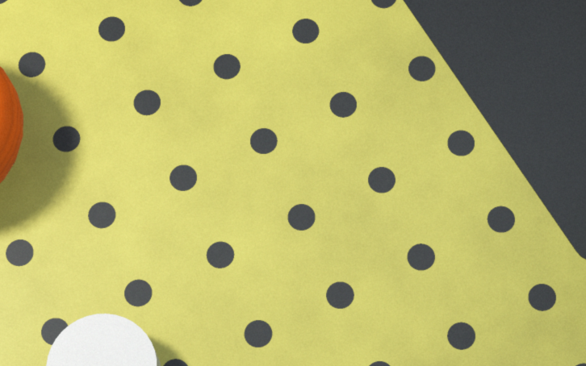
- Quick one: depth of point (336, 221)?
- 0.942 meters.
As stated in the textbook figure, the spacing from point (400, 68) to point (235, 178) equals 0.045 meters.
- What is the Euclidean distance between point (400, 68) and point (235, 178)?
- 0.045 meters.
